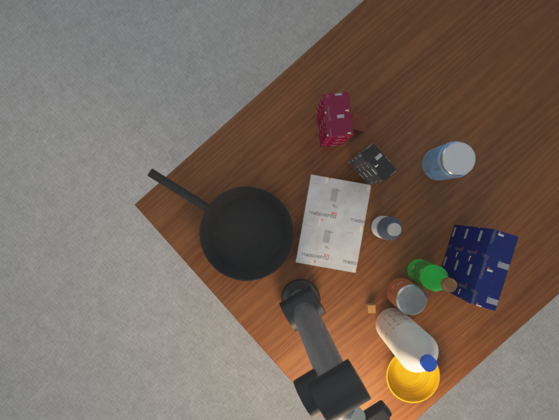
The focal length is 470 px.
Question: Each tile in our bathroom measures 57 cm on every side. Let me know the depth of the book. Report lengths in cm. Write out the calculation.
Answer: Actual size ≈ 15.8 cm
Endpoints: (303, 218), (363, 229)
Size in pixels = √((363 - 303)² + (229 - 218)²) = 61 px
Depth = focal length × actual size / size in pixels = 470 × 15.8 / 61 = 121.7 cm
